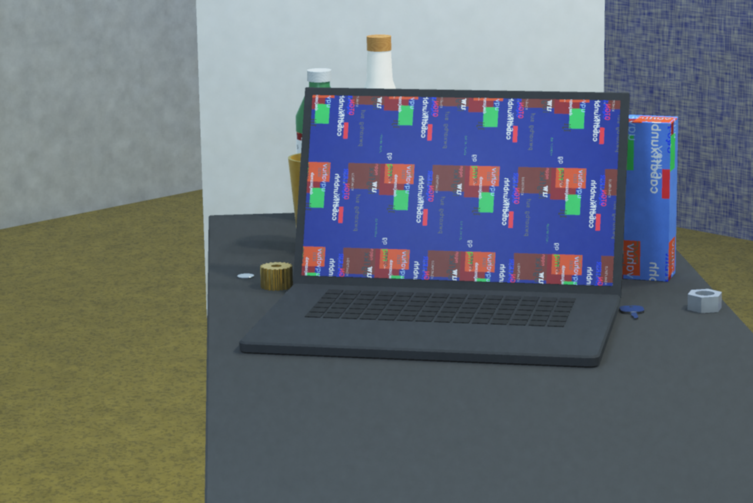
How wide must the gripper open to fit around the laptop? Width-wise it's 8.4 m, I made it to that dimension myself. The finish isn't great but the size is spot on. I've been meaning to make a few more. Roughly 0.35 m. The 8.4 m figure must have the wrong number or unit.
